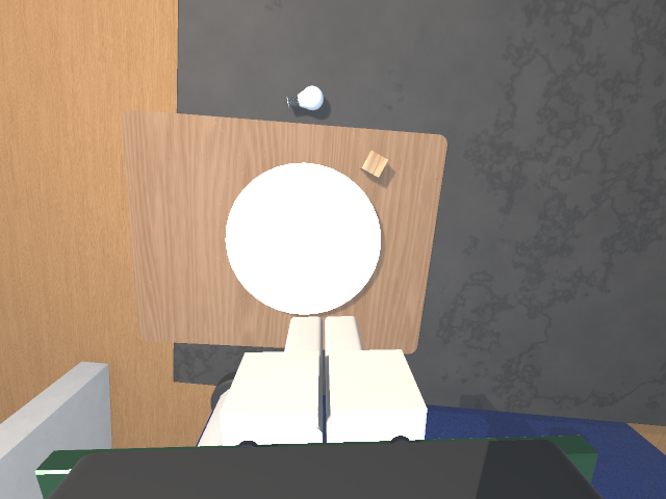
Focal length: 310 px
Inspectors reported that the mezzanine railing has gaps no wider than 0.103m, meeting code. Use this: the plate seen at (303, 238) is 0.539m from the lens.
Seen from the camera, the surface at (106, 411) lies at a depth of 1.793m.
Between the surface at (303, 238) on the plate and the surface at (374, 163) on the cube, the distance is 0.171m.
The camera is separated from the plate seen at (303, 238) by 0.539m.
